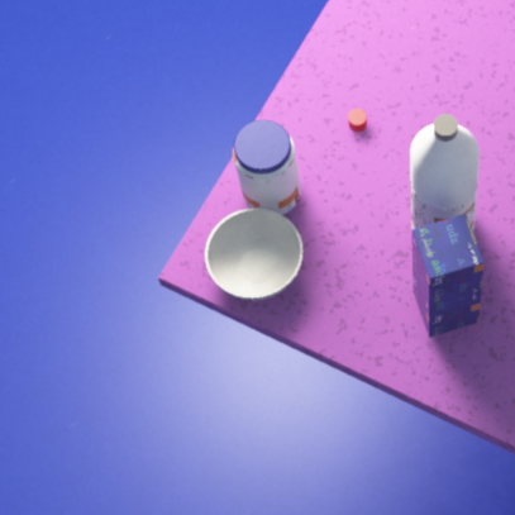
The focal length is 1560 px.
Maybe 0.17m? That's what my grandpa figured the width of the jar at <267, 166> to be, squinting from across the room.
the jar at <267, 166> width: 0.08m
